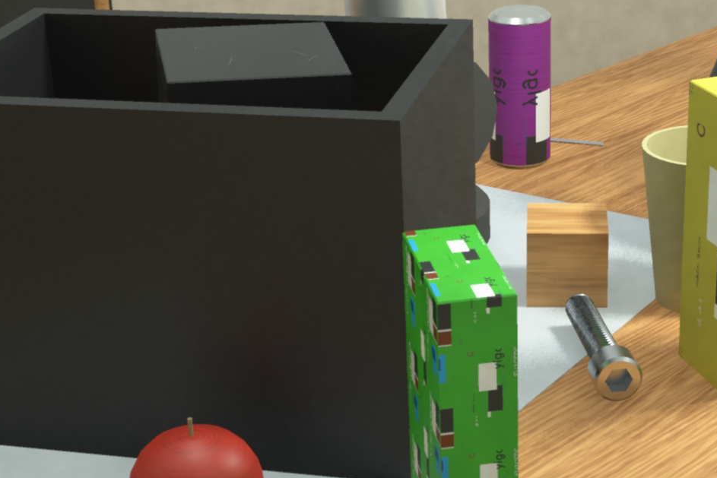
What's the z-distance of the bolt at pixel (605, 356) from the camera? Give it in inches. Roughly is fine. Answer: About 39 in.
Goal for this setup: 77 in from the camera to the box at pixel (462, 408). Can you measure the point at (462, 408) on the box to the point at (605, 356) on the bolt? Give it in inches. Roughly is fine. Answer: It's about 10 in.
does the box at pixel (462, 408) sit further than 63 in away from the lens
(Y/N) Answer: N
